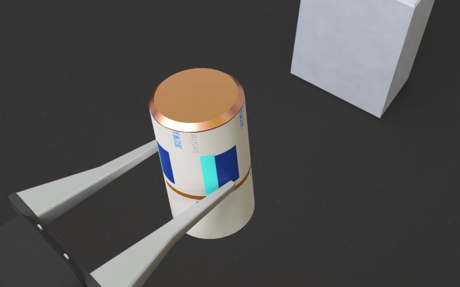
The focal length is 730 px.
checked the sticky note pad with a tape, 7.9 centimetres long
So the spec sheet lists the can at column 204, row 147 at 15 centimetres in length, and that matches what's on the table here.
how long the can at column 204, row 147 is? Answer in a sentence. The span of the can at column 204, row 147 along its longest direction is 15 centimetres.
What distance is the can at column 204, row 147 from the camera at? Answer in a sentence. Seen from the camera, the can at column 204, row 147 lies at a depth of 55.9 centimetres.
